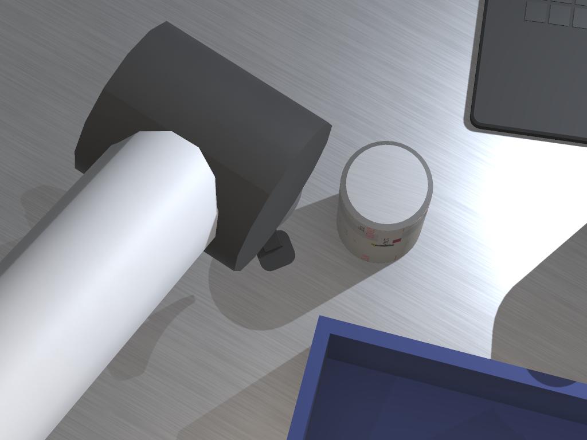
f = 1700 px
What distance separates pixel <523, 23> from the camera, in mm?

1345

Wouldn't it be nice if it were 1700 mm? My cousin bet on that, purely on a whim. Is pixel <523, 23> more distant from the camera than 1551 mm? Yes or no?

No.

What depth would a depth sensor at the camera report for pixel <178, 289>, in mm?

1309

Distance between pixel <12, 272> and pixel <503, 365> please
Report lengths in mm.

429

